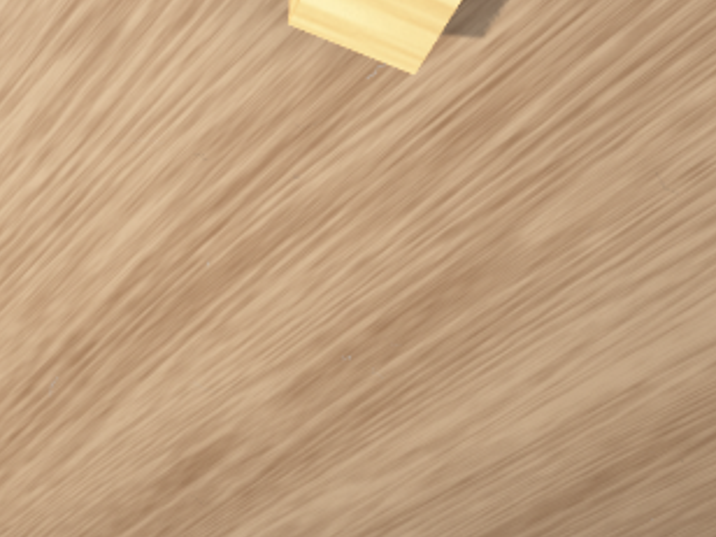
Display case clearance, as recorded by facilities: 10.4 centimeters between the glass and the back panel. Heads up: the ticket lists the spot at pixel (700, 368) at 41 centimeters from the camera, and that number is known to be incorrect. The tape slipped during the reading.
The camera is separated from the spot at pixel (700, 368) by 35.6 centimeters.
